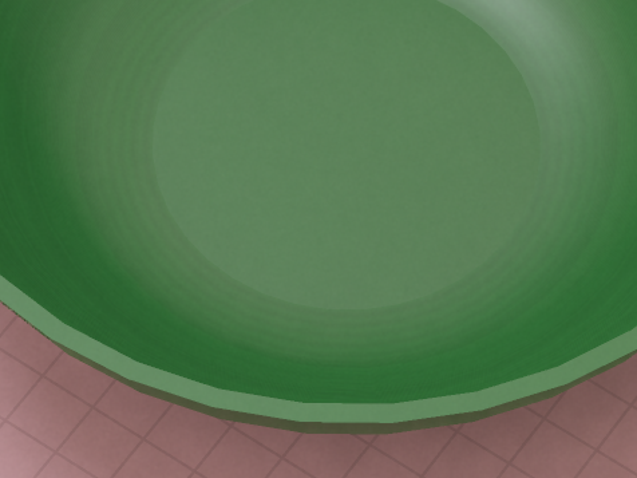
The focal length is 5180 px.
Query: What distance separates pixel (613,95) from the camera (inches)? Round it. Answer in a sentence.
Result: In camera coordinates, pixel (613,95) has a depth of 31 inches.
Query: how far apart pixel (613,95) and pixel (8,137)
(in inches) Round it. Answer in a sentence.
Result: The distance from pixel (613,95) to pixel (8,137) is 4 inches.
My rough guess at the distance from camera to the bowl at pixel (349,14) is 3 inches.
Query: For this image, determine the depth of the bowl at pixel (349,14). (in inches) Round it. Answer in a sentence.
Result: The bowl at pixel (349,14) has a depth from the camera of 31 inches.
